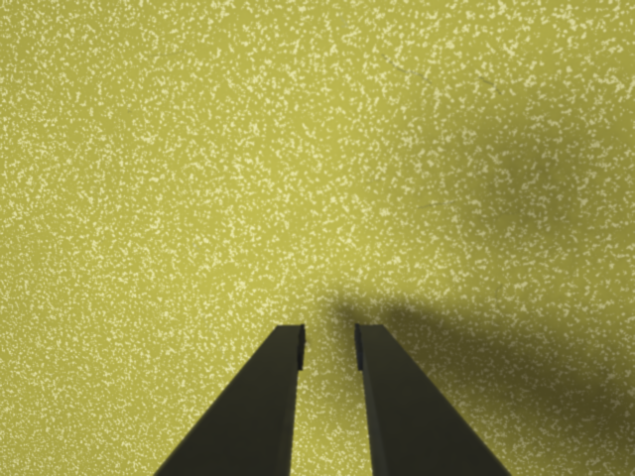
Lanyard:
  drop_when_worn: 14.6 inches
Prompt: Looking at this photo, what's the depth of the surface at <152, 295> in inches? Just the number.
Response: 7.1

